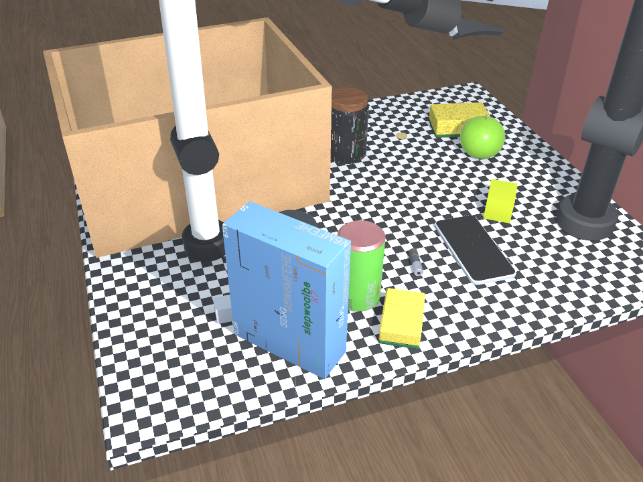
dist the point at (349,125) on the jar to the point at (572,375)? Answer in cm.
94
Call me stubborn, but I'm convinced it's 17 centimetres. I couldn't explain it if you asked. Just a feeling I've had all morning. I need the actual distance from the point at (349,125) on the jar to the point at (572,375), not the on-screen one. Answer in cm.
94
